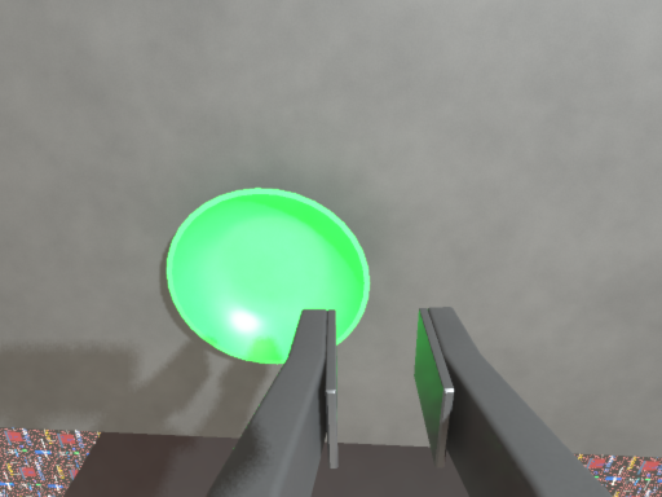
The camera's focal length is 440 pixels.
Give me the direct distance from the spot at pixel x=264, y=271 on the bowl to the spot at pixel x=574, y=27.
about 0.216 m
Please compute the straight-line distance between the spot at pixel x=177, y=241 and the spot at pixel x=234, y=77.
about 0.095 m
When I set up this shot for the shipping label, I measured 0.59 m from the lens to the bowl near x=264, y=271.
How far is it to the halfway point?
0.295 m
